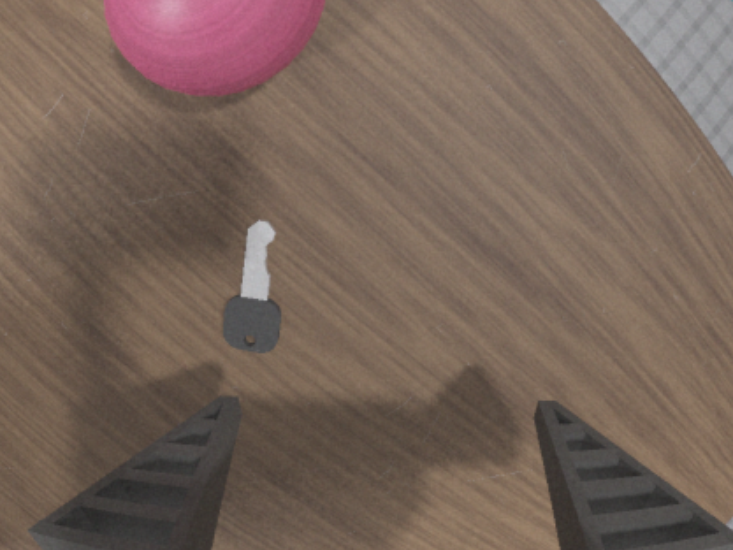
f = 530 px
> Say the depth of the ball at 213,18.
Approx. 0.098m.
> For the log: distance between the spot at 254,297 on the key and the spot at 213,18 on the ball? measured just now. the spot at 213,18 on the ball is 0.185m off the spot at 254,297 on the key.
0.185m.
